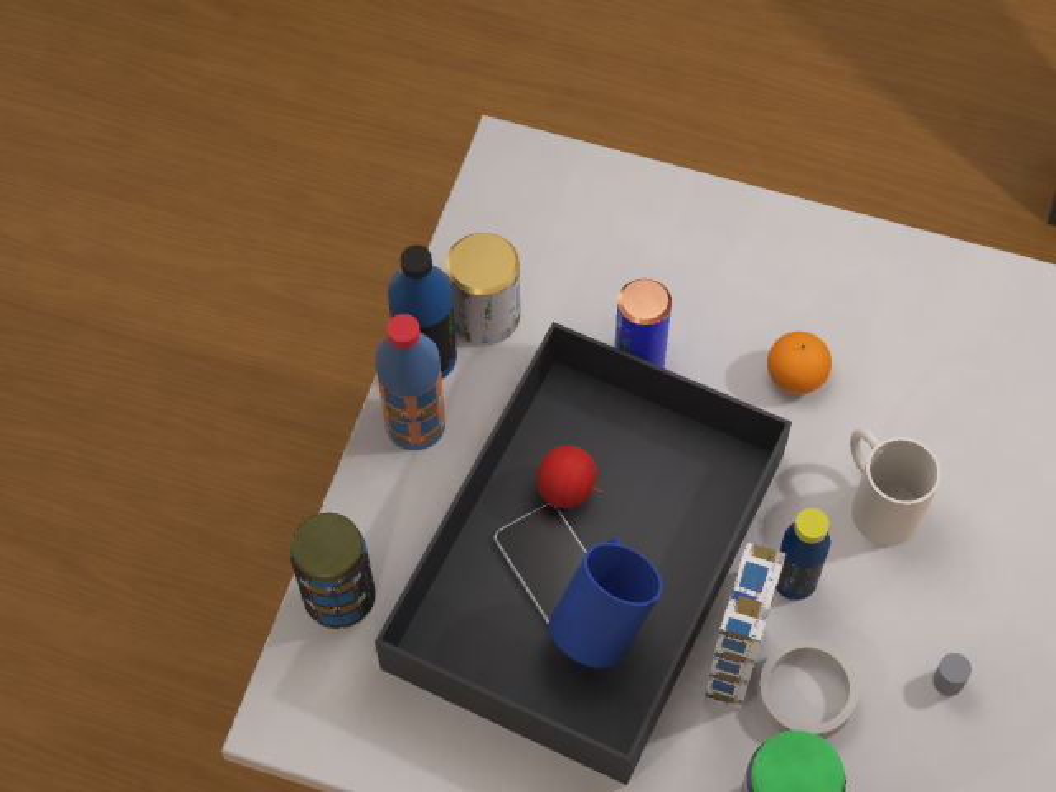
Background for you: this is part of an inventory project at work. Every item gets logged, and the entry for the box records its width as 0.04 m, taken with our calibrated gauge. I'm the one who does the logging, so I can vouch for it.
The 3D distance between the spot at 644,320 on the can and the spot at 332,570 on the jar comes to 0.44 m.
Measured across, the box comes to 0.04 m.
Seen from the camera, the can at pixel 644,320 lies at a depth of 2.08 m.
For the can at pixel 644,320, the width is 0.06 m.
